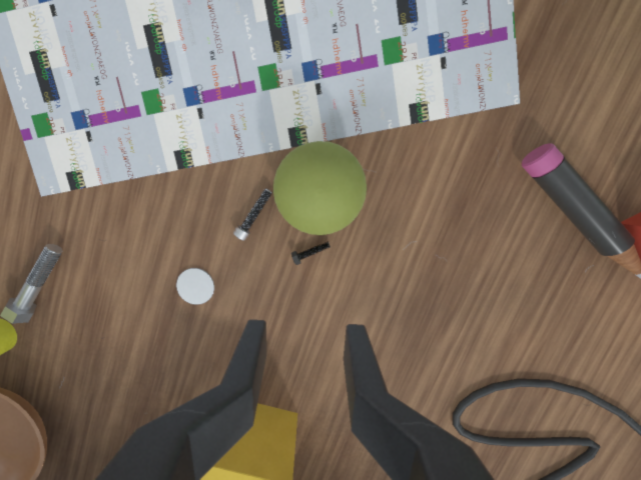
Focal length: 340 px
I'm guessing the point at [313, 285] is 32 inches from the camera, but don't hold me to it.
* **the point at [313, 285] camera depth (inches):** 9
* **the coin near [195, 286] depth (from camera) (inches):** 9
